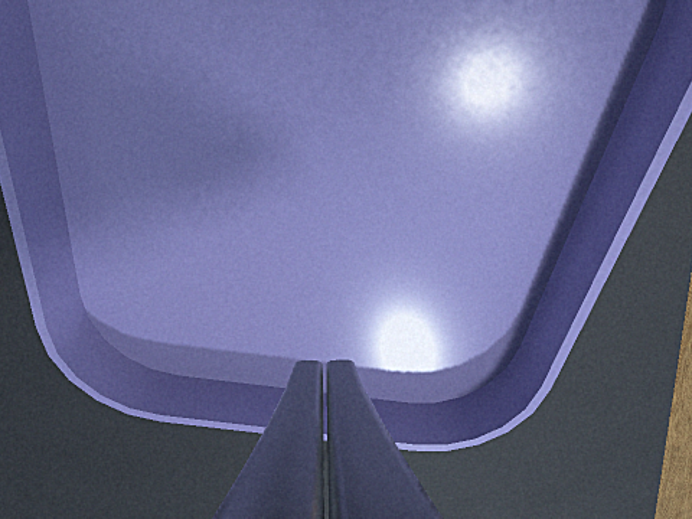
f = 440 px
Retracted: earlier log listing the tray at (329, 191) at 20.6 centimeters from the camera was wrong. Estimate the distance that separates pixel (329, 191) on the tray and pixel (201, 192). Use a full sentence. A string stretched from pixel (329, 191) on the tray to pixel (201, 192) would measure 6.3 centimeters.
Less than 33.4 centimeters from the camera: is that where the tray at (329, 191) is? yes
